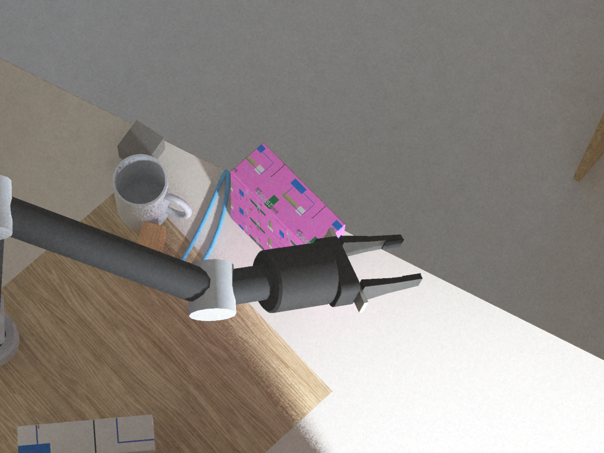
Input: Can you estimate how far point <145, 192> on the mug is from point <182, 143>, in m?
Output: 0.95 metres
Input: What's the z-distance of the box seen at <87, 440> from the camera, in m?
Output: 2.68 metres
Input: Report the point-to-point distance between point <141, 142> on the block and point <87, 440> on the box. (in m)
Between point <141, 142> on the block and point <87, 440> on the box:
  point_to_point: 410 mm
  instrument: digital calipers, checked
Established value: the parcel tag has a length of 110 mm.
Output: 0.41 metres
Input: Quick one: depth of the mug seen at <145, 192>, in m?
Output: 2.81 metres
